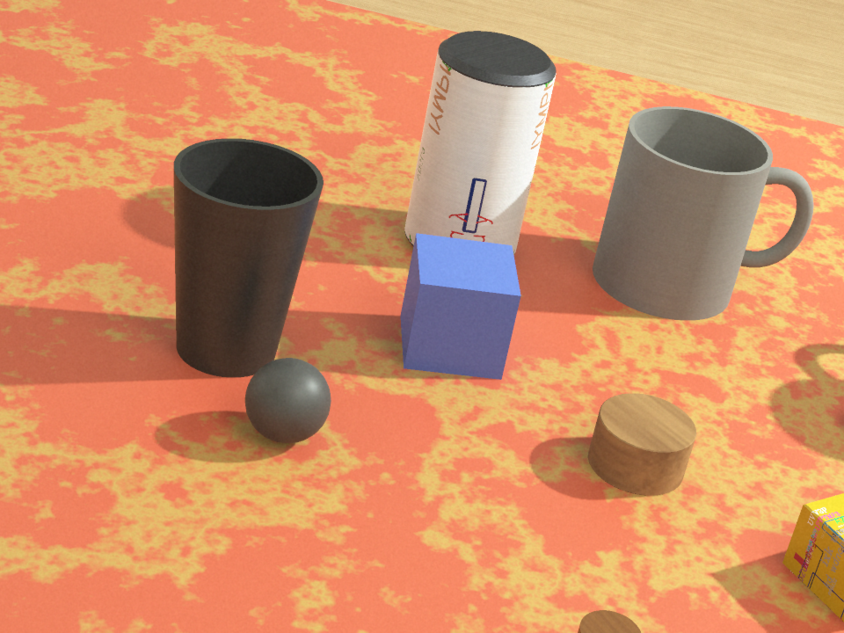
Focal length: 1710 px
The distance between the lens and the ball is 0.778 m.
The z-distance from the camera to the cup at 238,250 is 0.792 m.
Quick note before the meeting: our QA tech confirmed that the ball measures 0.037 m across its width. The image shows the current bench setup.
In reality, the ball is 0.037 m wide.
